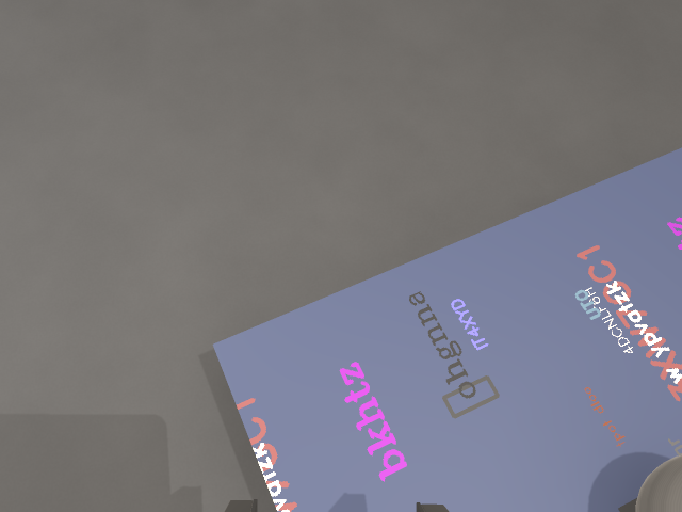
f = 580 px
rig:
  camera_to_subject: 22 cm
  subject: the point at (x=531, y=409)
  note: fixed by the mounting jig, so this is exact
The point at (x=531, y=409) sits 22 cm from the camera.
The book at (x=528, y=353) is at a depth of 22.9 cm.
